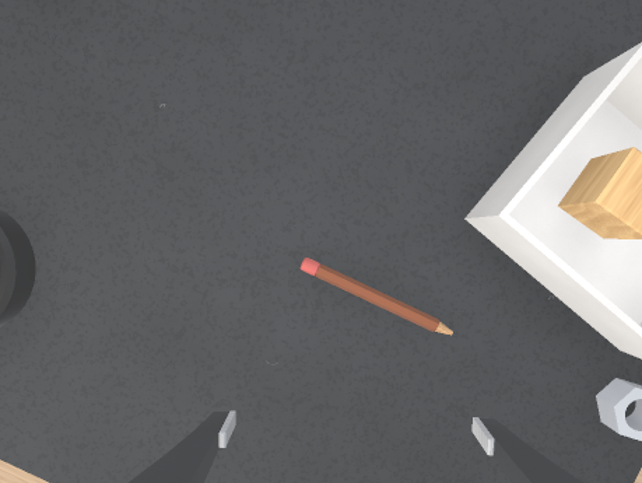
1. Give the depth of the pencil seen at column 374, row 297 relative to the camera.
25.4 cm
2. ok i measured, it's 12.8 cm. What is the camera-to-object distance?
12.8 cm
